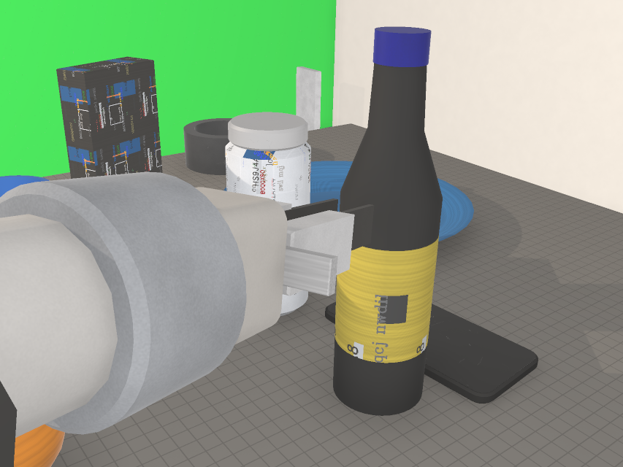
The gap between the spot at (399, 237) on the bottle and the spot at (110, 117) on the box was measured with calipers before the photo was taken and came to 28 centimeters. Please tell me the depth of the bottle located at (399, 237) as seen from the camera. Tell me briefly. 26.7 centimeters.
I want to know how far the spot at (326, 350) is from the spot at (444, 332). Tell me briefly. Straight line: 6.6 centimeters.
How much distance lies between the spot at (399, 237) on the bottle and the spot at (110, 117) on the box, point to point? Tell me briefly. 28 centimeters
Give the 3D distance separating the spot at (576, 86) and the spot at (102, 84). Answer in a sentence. It comes to 202.3 centimeters.
